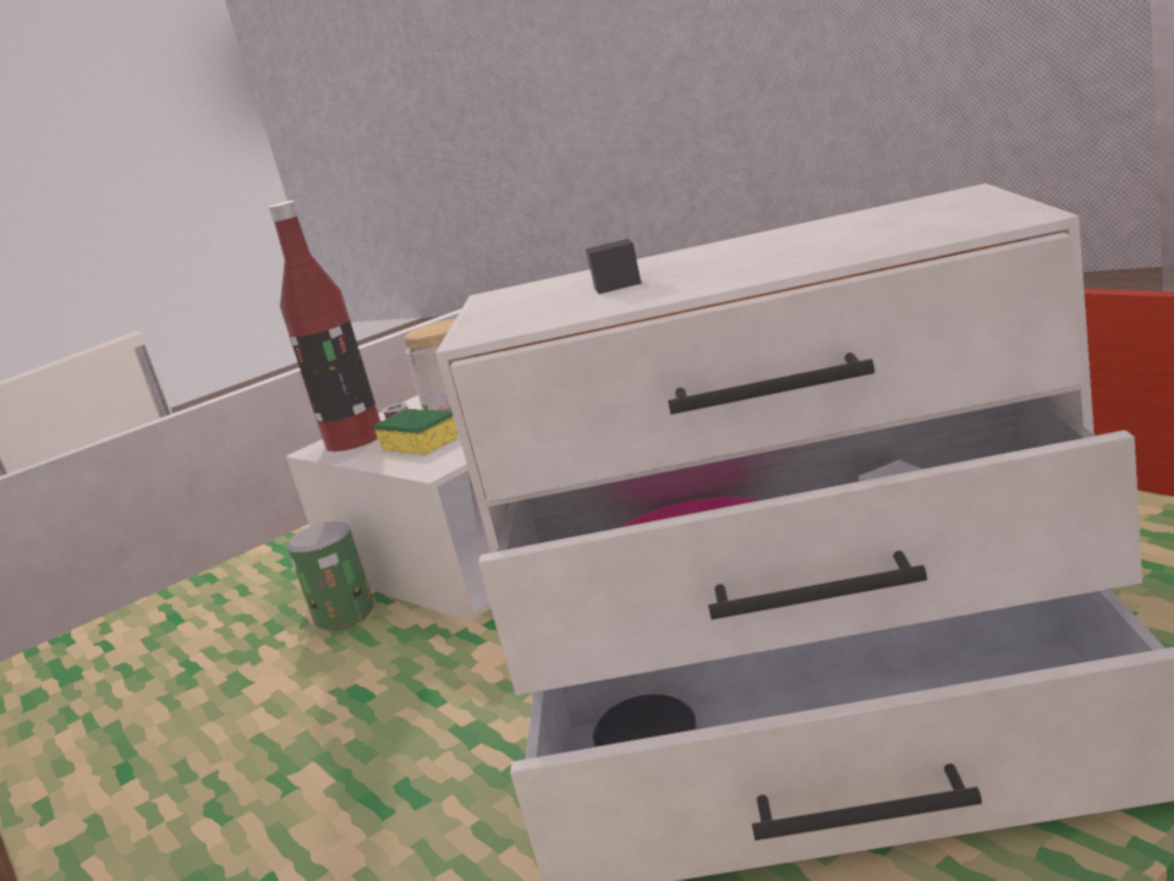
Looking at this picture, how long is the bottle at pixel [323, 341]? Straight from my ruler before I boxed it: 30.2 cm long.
30.2 cm

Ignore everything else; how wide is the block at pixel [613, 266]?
3.7 cm

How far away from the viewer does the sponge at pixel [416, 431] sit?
122.2 cm

